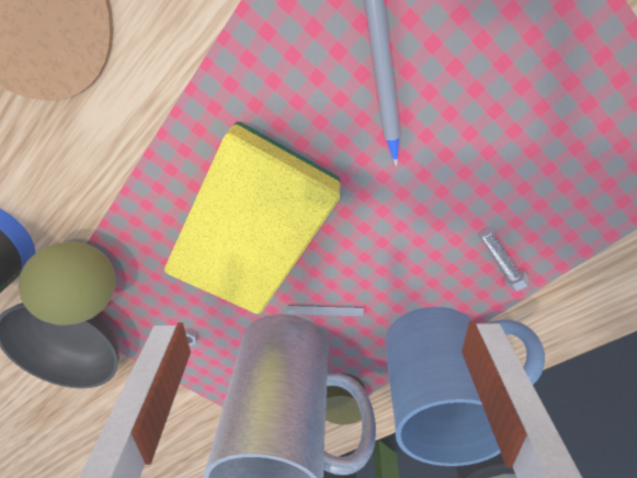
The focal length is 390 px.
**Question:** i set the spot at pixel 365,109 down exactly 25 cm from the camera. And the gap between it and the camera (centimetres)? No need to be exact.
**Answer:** 25 cm

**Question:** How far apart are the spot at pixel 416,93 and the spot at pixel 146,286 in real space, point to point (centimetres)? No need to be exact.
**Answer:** 27 cm

